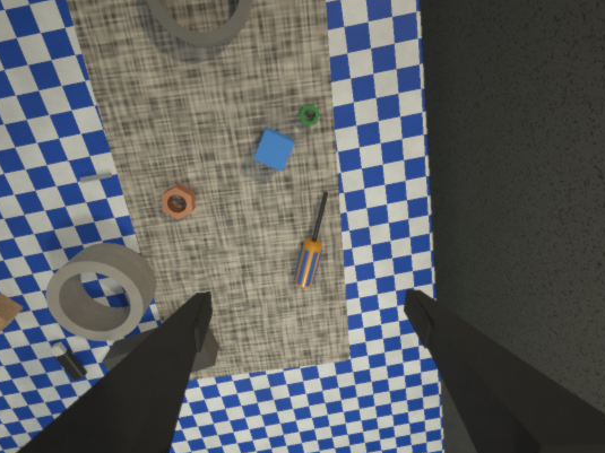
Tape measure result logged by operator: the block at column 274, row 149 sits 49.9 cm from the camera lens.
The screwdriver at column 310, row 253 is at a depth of 57.5 cm.
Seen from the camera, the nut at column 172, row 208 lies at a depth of 54.9 cm.
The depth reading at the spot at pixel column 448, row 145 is 120.7 cm.
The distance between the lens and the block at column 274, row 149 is 49.9 cm.
